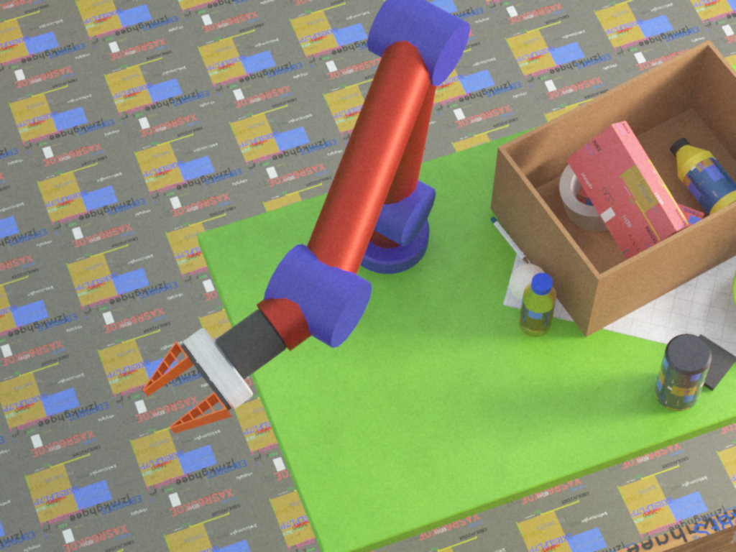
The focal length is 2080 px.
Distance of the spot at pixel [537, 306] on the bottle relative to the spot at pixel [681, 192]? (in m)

Approximately 0.35 m

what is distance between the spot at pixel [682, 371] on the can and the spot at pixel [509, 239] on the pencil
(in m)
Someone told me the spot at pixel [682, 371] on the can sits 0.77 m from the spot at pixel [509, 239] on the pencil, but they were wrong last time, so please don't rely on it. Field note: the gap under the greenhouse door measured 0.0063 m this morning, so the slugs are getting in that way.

Approximately 0.38 m

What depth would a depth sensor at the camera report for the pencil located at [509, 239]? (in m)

Approximately 3.14 m

